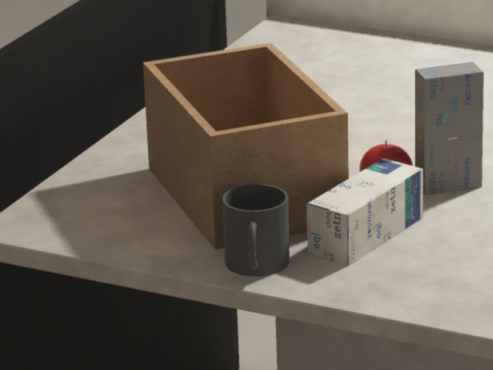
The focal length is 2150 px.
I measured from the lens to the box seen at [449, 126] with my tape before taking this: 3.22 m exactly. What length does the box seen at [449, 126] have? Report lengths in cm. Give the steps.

Distance ≈ 322.0 cm (from the question)
Edges: (449, 65), (449, 190)
Size in the image = 190 − 65 = 125 px
True size = distance × size in the image ÷ focal length = 322.0 × 125 ÷ 2150 = 18.7 cm
